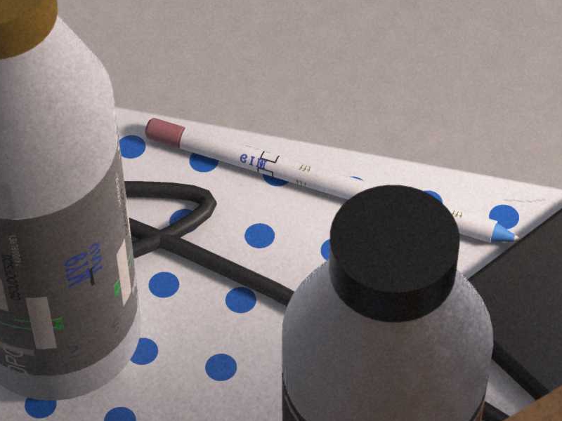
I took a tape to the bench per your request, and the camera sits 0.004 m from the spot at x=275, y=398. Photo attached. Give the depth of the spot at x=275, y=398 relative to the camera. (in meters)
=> Roughly 0.582 m. The 0.004 m figure must have the wrong number or unit.
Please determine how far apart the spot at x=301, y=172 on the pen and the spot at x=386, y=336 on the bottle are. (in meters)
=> I'd say 0.175 m.
